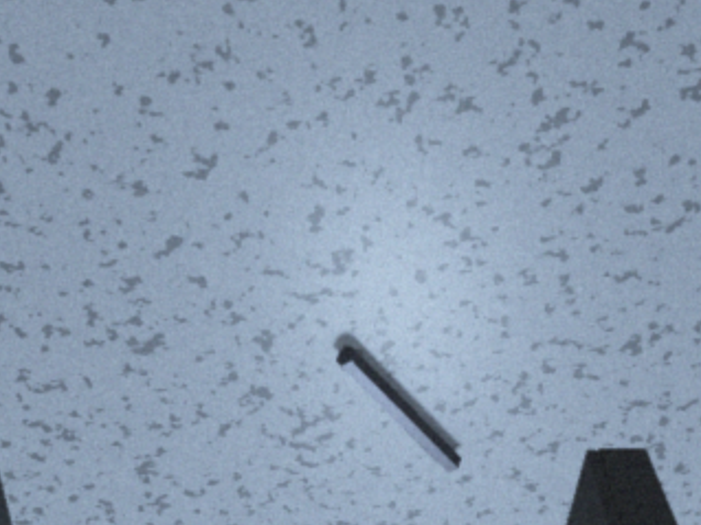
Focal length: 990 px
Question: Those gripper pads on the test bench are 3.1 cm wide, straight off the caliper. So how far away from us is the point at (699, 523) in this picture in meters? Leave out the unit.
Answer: 0.307

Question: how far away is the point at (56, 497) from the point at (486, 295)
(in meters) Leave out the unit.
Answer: 0.137

